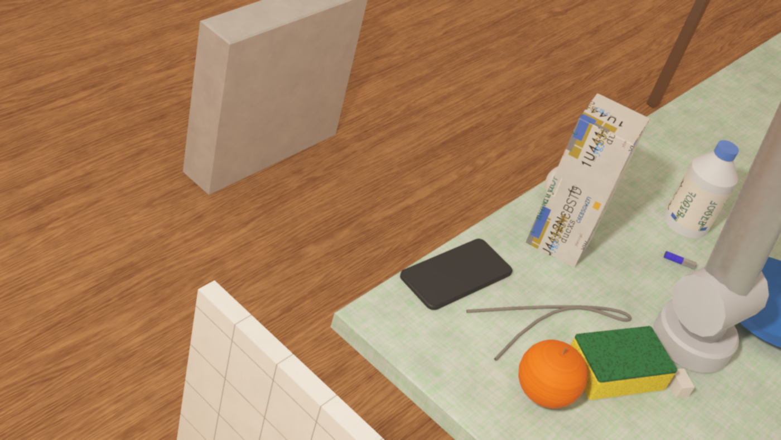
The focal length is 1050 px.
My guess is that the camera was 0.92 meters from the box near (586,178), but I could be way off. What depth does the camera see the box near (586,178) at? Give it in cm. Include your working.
Actual size ≈ 22.5 cm
Edges: (548, 254), (621, 104)
Size in pixels = sqrt((621 - 548)^2 + (254 - 104)^2) = 167 px
Distance = focal length * actual size / size in pixels = 1050 * 22.5 / 167 = 141.5 cm
